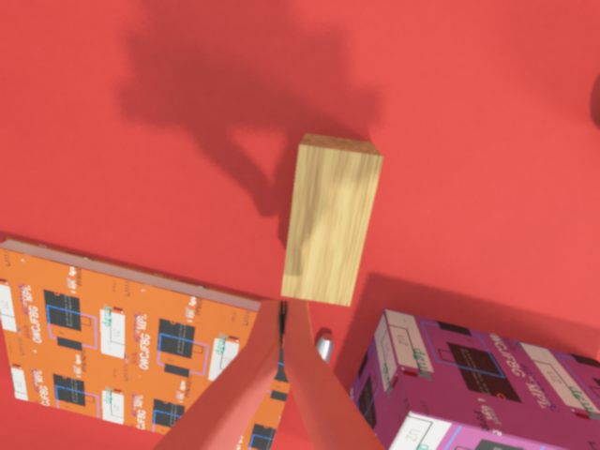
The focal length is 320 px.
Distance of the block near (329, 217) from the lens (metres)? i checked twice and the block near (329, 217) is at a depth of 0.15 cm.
I think there's been a mix-up: it looks like 0.15 meters, not 0.15 cm.

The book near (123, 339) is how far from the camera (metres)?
0.229 meters from the camera.

